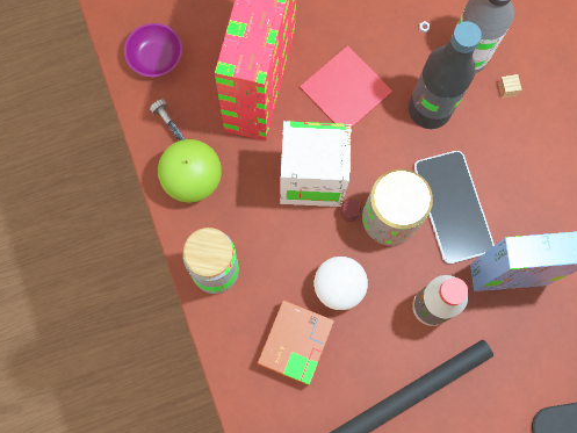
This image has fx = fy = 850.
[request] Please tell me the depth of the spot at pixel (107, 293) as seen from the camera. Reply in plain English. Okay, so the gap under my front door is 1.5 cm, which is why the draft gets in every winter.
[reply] The spot at pixel (107, 293) is at a depth of 169.3 cm.
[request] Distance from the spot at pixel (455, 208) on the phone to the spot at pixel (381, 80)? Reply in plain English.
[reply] Taking depth into account, the spot at pixel (455, 208) on the phone and the spot at pixel (381, 80) are 20.2 cm apart.
